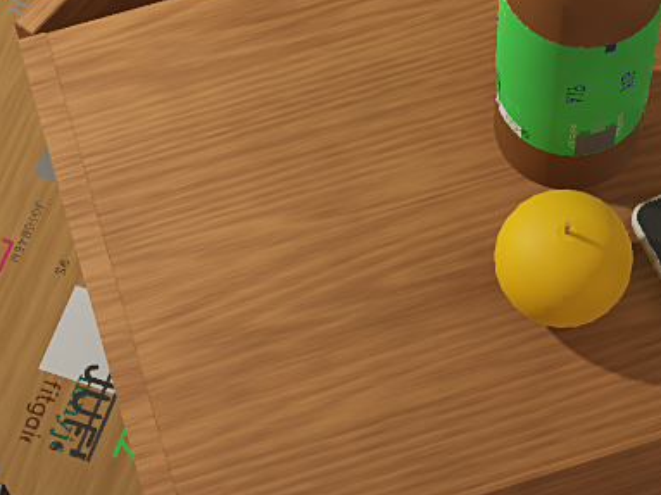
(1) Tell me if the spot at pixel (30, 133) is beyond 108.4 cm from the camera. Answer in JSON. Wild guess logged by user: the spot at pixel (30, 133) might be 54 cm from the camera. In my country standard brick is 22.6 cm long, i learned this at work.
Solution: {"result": true}
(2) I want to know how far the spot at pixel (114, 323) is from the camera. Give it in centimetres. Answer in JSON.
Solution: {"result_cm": 113.4}
